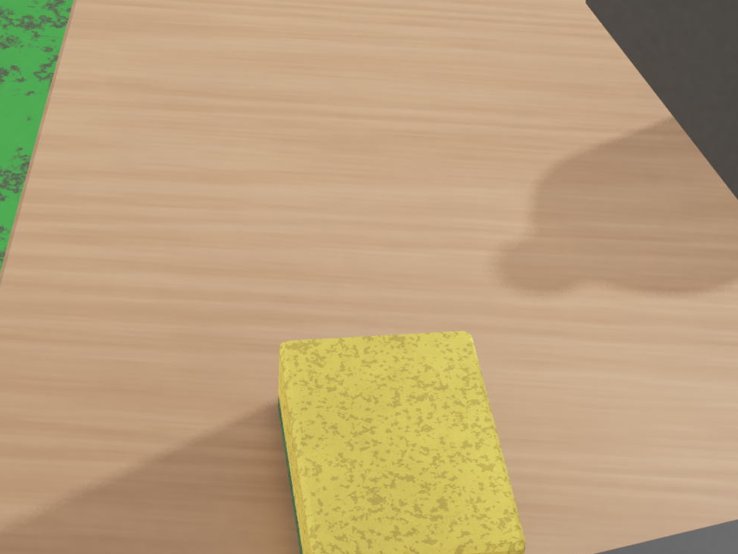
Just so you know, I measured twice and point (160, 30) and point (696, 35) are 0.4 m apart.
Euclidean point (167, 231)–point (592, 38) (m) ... 0.28
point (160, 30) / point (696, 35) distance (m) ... 0.4
